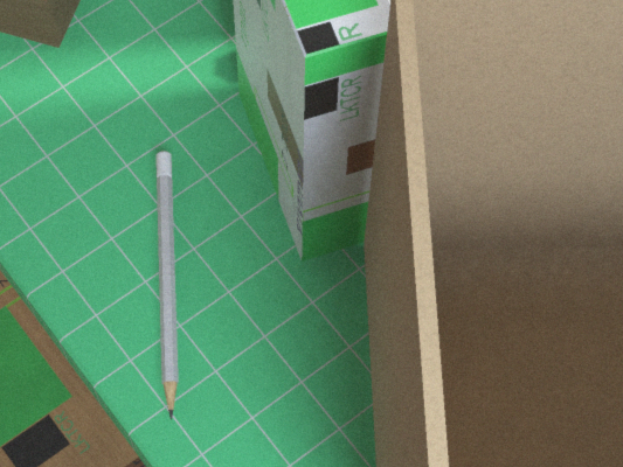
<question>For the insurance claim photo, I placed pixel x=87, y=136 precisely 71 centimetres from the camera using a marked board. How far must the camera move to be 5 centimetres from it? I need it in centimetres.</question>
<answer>66 centimetres</answer>
